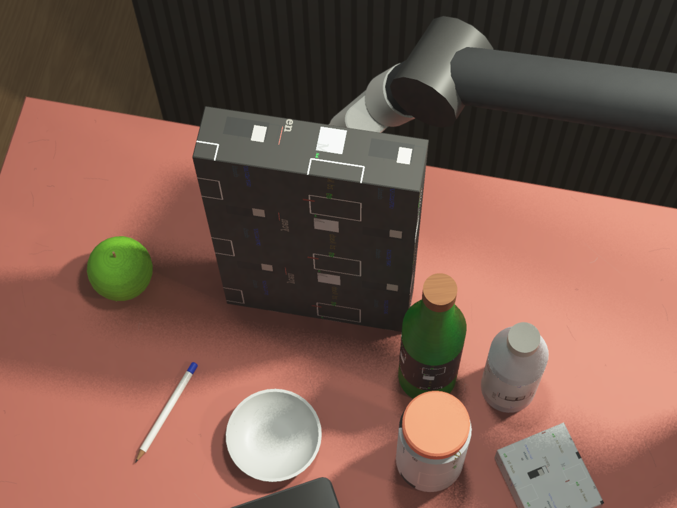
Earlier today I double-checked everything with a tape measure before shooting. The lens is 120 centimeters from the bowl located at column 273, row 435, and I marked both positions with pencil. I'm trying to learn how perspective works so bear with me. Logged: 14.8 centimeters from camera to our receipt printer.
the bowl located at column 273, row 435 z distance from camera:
120 centimeters.
